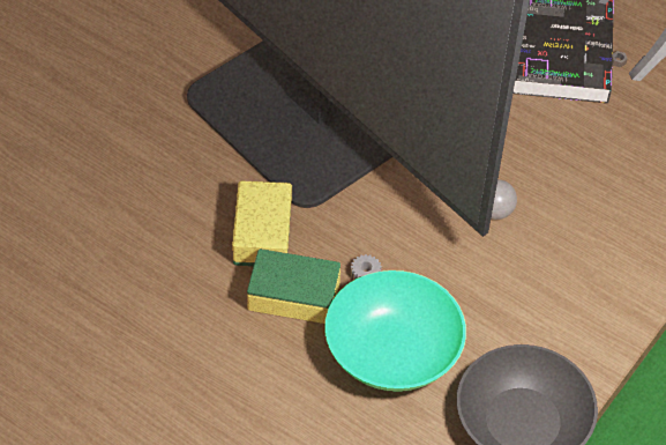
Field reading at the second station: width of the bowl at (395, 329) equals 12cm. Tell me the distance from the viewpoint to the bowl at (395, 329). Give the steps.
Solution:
Physical size = 12.0 cm (from the question)
Edge pixels: (326, 330), (465, 330)
Size in the image = 465 − 326 = 139 px
Focal length ≈ 1620 px
Distance from the camera = focal length × physical size ÷ size in the image = 1620 × 12.0 ÷ 139 = 139.9 cm
